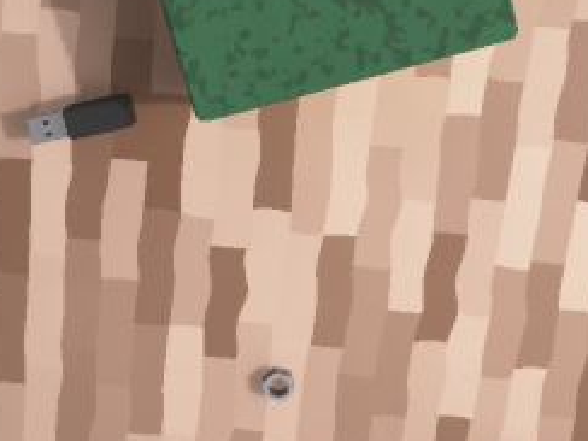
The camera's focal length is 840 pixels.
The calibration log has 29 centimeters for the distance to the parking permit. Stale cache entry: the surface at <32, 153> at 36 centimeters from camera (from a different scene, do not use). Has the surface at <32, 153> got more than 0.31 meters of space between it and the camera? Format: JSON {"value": false}
